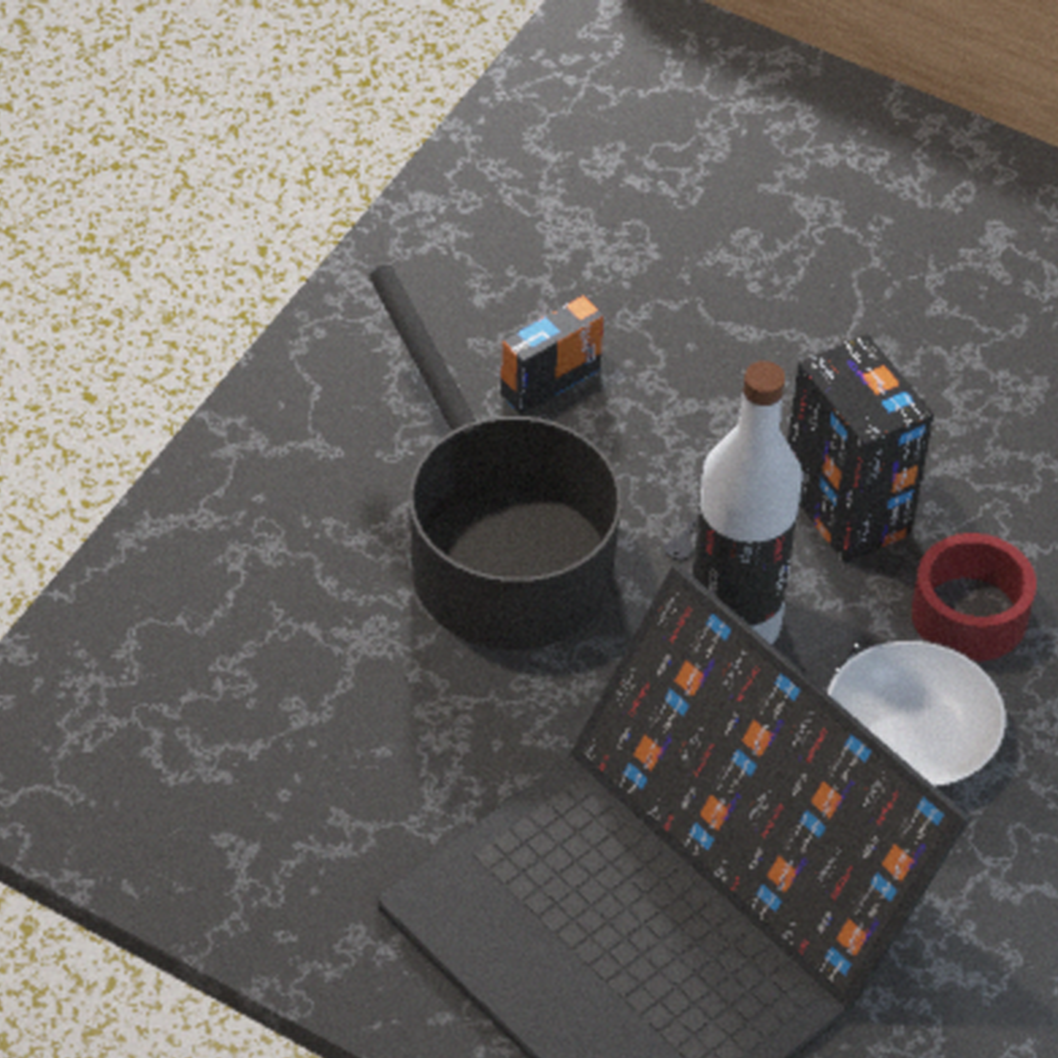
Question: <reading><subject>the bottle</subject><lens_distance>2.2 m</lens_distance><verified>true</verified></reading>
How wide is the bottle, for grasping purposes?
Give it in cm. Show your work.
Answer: Depth = 220.0 cm (given)
Edge pixels: (703, 493), (797, 506)
Size in the image = √((797 - 703)² + (506 - 493)²) = 95 px
Focal length ≈ 3590 px
True size = depth × size in the image / focal length = 220.0 × 95 / 3590 = 5.8 cm
